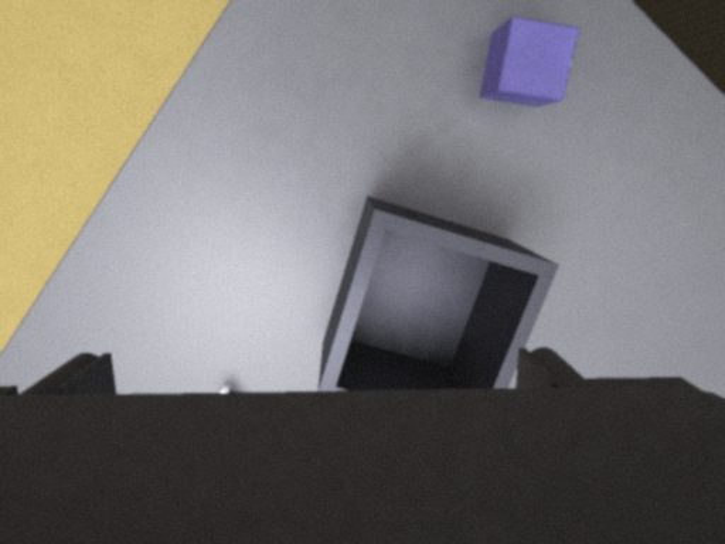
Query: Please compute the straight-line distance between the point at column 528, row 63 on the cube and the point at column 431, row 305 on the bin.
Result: About 15cm.
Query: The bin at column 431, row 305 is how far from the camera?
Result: About 30.3cm.
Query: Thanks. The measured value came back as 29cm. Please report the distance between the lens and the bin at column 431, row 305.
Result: 29cm.
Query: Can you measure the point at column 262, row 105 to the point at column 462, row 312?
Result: About 17.1cm.
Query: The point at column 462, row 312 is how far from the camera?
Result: About 29.2cm.
